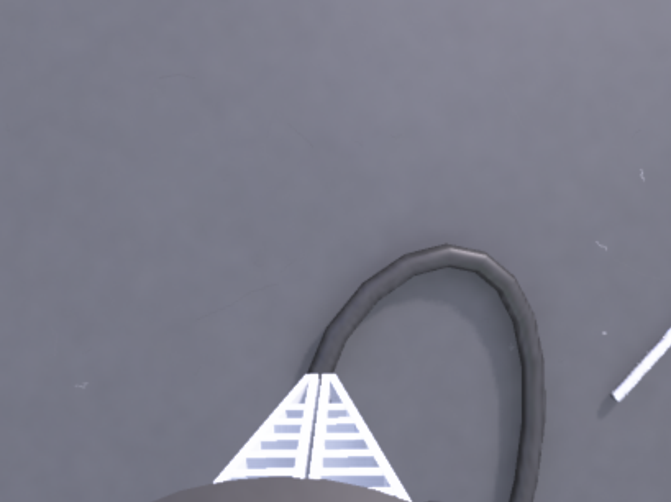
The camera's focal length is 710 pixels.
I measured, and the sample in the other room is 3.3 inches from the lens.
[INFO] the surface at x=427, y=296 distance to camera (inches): 7.6
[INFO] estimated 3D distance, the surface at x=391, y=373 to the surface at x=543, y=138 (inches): 3.1
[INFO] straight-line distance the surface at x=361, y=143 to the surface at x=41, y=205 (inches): 3.2
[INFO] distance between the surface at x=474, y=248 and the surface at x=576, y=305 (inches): 1.4
